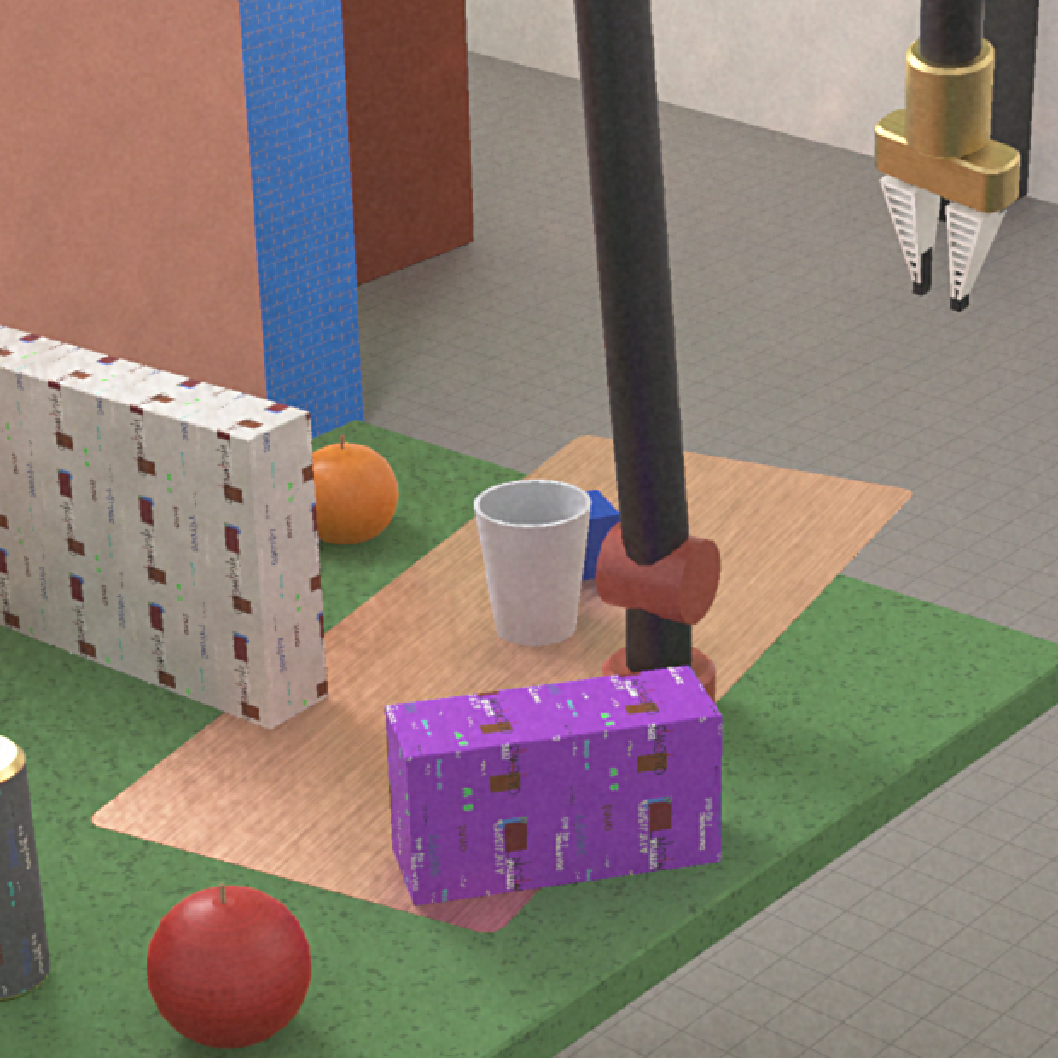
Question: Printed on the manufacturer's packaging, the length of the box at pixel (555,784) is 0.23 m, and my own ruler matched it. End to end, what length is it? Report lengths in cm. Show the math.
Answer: Real size = 23.0 cm (given)
Answer: 23.0 cm
